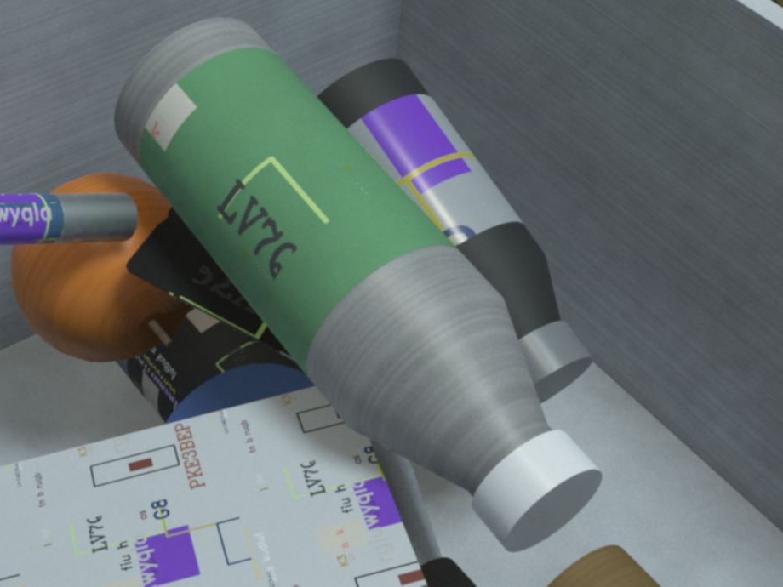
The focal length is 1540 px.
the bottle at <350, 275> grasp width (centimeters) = 5.1
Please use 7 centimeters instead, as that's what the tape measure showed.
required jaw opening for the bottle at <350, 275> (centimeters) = 7
